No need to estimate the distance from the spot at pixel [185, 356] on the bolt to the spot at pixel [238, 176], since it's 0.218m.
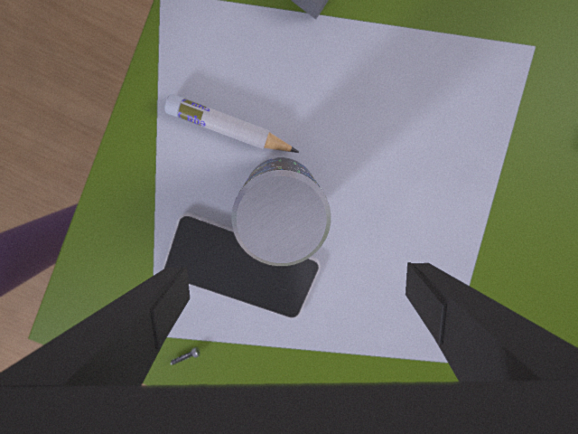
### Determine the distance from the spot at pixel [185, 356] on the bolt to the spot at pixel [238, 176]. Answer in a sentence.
No need to estimate: it's 0.218m.

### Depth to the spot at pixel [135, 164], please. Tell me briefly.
Depth: 0.346m.

